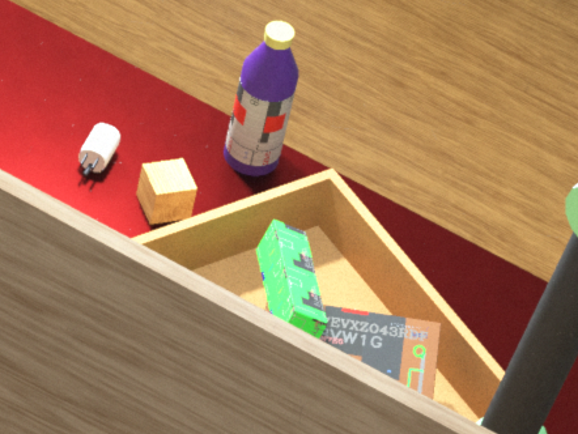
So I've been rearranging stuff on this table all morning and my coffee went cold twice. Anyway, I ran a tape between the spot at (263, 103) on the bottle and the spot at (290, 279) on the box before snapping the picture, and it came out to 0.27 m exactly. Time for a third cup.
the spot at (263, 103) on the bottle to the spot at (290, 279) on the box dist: 0.27 m
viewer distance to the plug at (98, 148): 4.7 m
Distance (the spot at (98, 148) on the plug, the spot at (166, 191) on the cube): 0.1 m
